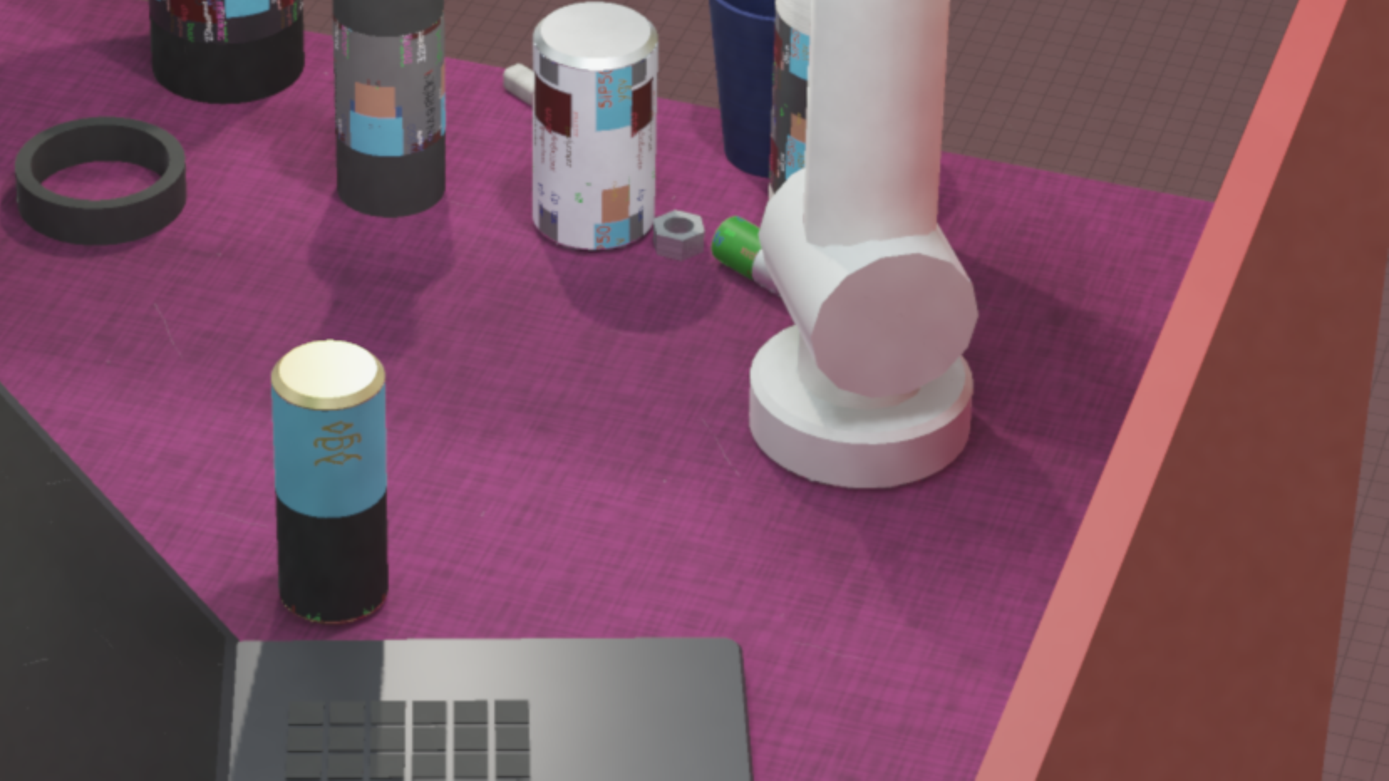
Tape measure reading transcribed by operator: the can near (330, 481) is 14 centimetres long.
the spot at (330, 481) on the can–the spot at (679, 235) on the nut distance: 37 centimetres.
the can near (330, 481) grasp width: 5 centimetres.
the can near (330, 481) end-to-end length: 14 centimetres.
